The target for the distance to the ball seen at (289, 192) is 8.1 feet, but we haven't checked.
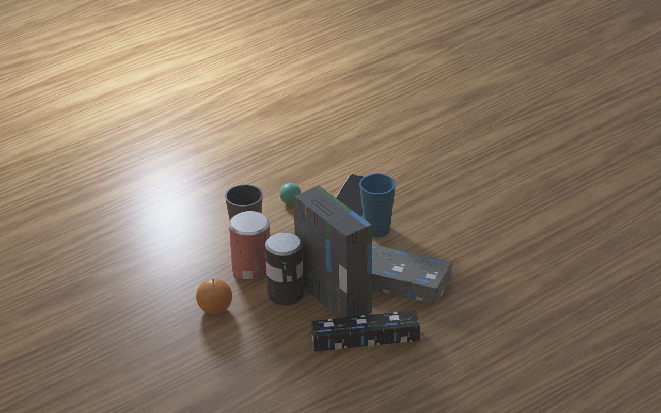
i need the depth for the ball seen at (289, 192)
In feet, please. 10.2
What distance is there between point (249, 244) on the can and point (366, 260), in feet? 0.8
